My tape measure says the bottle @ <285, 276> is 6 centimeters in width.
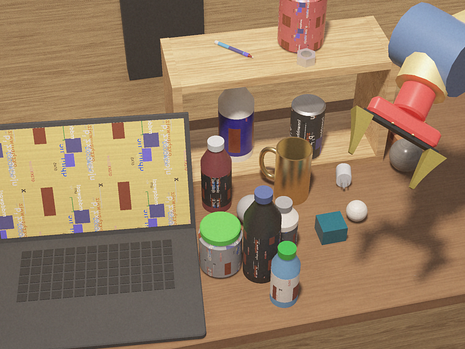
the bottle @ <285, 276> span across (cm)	6
